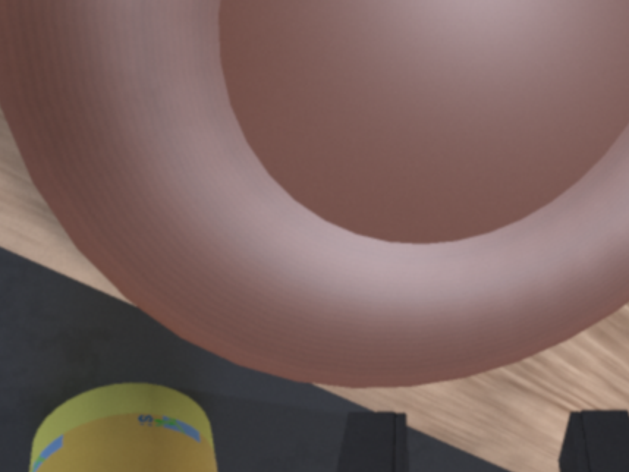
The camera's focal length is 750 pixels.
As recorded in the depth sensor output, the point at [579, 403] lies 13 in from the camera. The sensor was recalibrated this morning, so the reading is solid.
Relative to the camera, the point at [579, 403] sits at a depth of 13 in.
